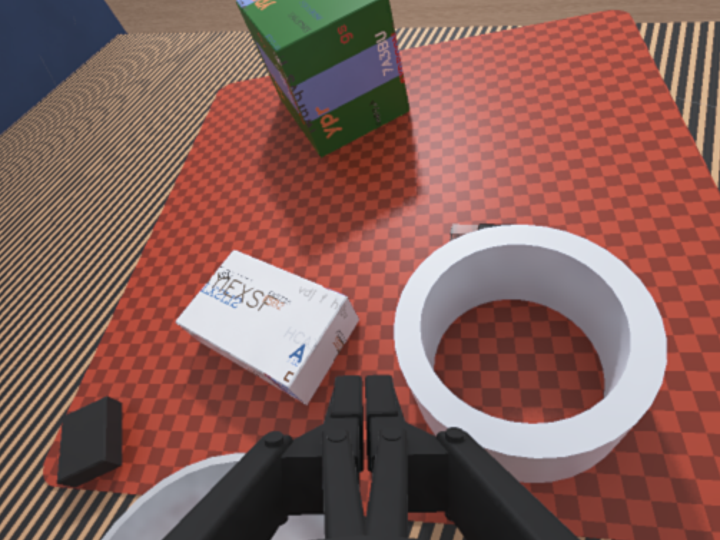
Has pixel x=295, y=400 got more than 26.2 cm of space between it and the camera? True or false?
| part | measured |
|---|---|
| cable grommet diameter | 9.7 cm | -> false
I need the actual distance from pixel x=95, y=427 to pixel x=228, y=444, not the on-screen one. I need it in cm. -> 7.4 cm
